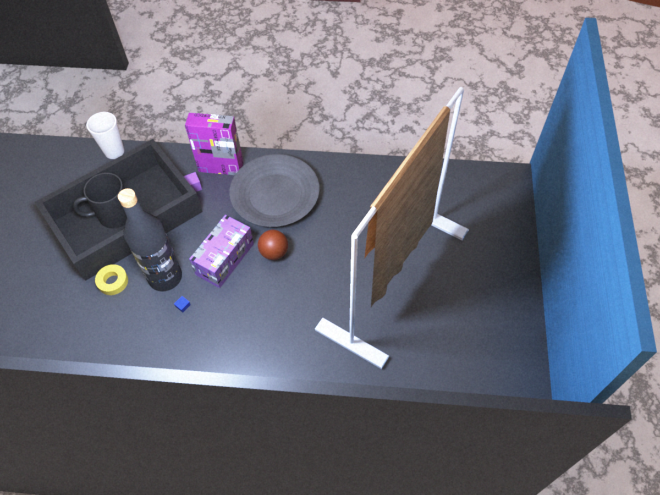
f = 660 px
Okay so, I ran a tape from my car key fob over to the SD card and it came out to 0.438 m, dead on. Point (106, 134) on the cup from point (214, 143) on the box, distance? 0.265 m.
